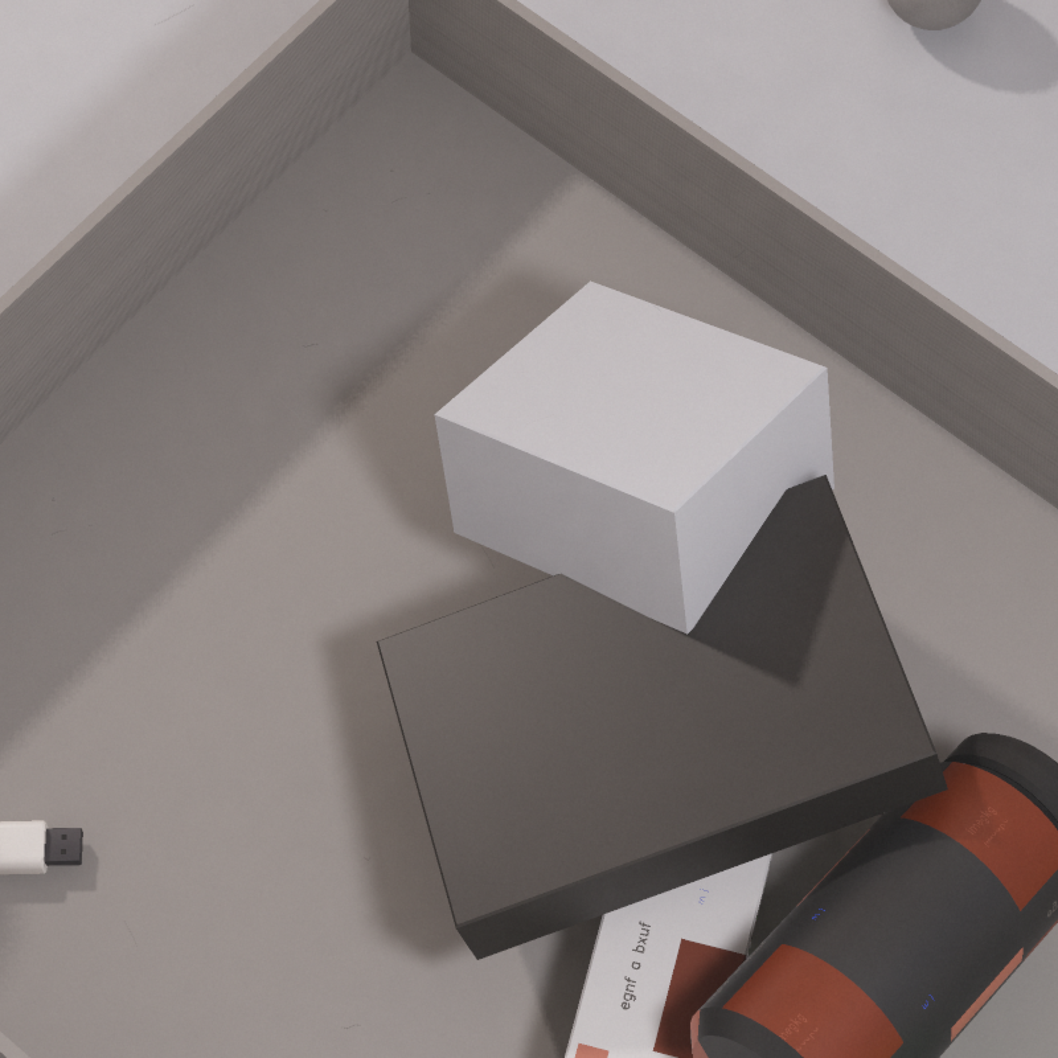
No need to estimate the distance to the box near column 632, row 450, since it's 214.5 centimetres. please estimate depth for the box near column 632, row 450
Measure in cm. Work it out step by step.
Depth = 214.5 cm (your figure)
No estimate is needed, so the answer is 214.5 cm.
